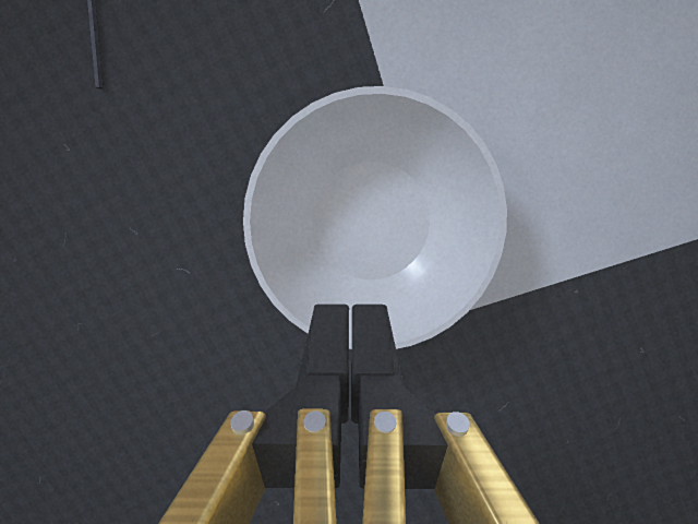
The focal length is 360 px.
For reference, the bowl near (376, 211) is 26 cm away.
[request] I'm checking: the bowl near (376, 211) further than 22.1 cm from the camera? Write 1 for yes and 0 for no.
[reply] 1
